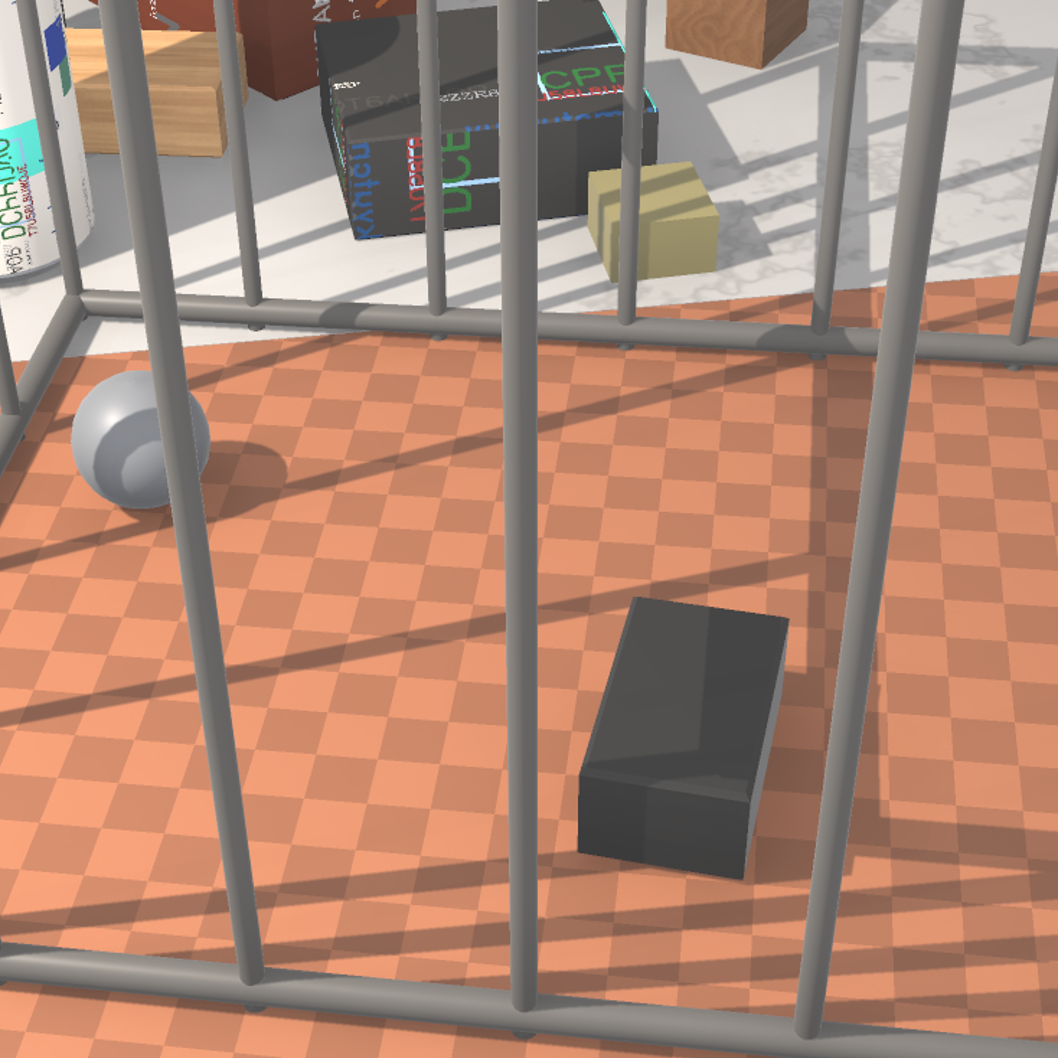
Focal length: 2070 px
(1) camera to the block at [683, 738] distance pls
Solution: roughly 377 mm
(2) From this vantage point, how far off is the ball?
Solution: roughly 452 mm
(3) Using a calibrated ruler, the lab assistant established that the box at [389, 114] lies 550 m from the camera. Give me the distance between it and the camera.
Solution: 550 m can't be right. It looks like about 554 mm.
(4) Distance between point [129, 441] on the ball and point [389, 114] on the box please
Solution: roughly 152 mm
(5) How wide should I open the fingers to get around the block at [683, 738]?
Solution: roughly 32 mm
